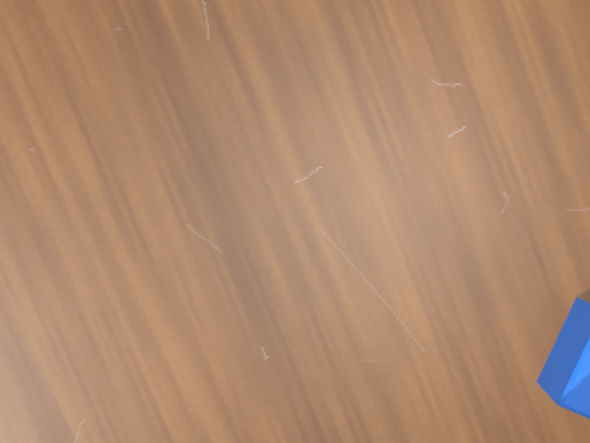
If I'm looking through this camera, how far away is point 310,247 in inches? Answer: 8.4in
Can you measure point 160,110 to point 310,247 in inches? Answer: 1.8in
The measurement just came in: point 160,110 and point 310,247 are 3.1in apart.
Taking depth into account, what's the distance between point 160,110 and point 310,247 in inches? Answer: 3.1in
